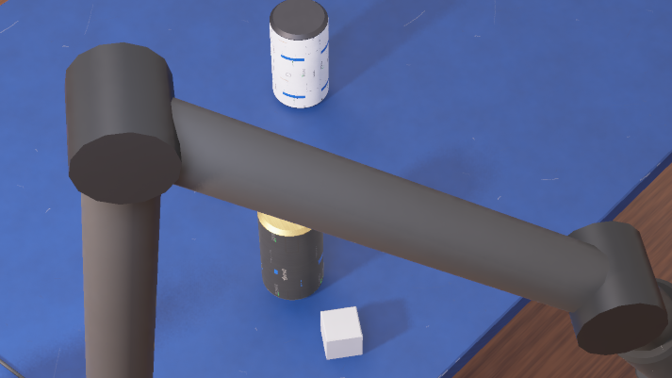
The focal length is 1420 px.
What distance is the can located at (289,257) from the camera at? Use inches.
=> 56.5 inches
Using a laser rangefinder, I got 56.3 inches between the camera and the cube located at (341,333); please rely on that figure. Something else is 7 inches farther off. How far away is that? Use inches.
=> 63.3 inches
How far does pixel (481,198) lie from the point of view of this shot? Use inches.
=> 62.4 inches
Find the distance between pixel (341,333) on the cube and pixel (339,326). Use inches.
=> 0.3 inches
